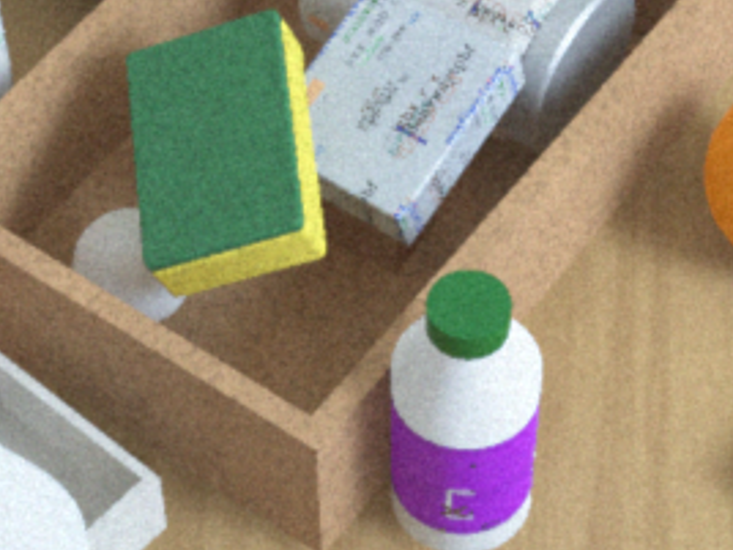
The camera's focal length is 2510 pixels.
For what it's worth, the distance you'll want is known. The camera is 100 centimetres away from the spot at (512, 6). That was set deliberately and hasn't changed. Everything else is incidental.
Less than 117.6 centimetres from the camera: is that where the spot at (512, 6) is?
yes

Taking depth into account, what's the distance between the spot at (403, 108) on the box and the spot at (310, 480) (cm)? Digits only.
15.8

